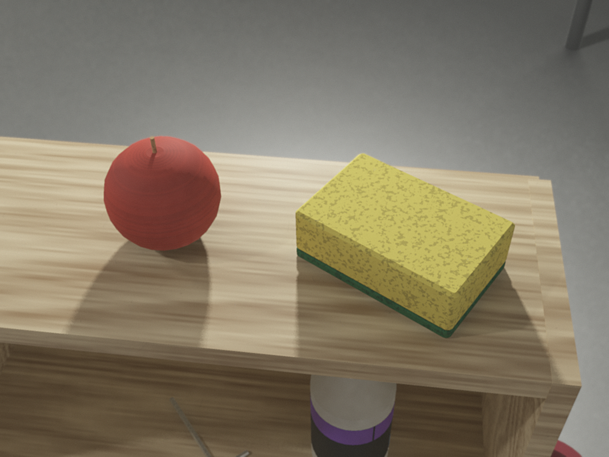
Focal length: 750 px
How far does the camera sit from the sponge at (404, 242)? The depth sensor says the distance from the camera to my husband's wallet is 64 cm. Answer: The depth is 40.5 cm.
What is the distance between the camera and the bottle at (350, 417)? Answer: The bottle at (350, 417) sits about 50.1 cm away.
